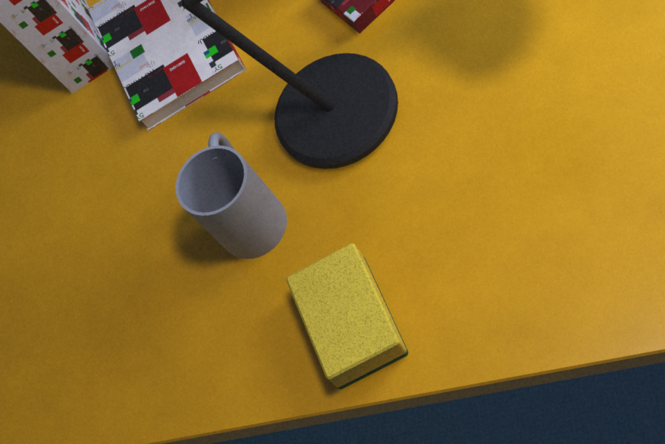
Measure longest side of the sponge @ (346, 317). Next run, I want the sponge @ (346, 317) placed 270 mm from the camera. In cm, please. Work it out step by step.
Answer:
Depth: about 101.4 cm
Opposite edges: (319, 260), (371, 373)
Size in pixels = sqrt((371 - 319)^2 + (373 - 260)^2) = 124 px
Focal length: about 1120 px
True size = depth * size in pixels / focal length = 101.4 * 124 / 1120 = 11.2 cm
